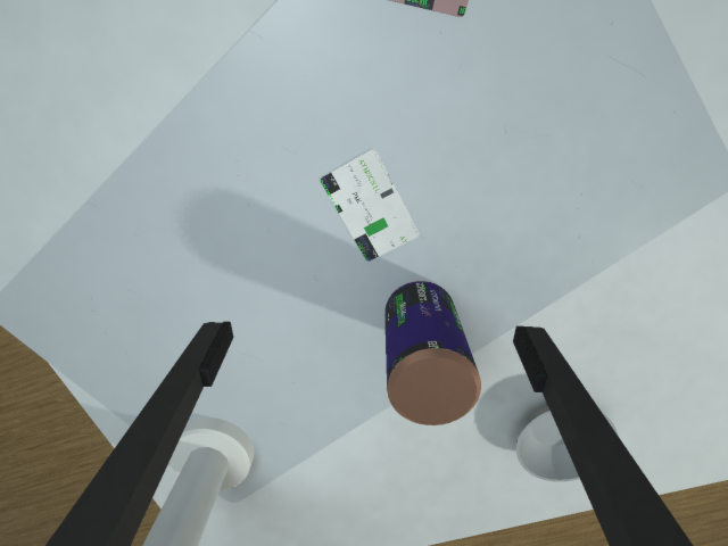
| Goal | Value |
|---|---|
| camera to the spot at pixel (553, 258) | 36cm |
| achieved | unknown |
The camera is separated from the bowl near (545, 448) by 46cm.
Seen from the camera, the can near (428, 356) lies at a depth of 29cm.
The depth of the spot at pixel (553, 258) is 39cm.
